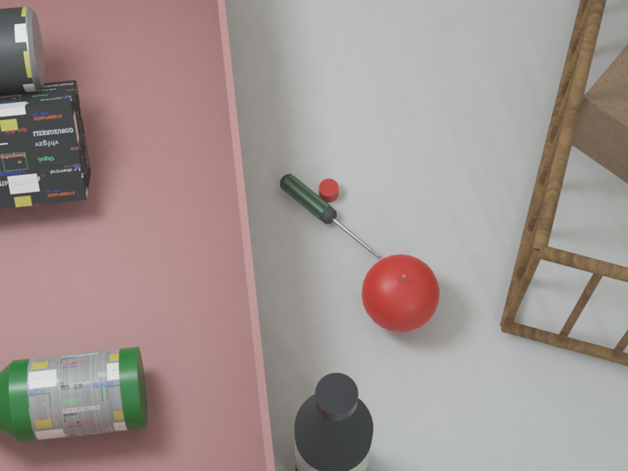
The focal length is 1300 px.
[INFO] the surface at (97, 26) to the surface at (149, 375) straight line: 14.3 in
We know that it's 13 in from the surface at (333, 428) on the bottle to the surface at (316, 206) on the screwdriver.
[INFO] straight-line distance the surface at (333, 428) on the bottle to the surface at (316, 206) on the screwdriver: 13 in
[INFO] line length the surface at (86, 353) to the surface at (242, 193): 7.9 in
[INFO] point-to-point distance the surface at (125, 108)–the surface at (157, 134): 1.8 in
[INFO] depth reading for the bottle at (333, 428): 38.8 in
